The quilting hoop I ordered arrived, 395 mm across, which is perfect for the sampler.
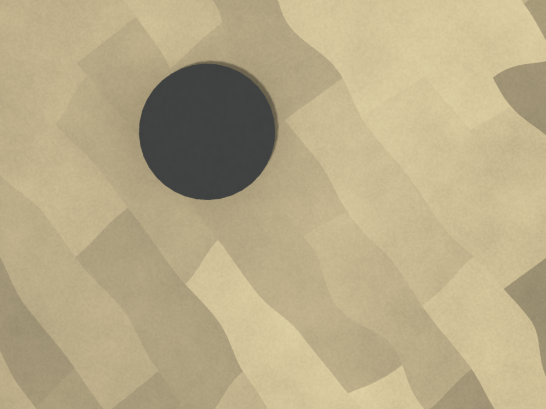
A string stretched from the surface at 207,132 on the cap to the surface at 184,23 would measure 37 mm.
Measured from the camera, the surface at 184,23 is 377 mm away.
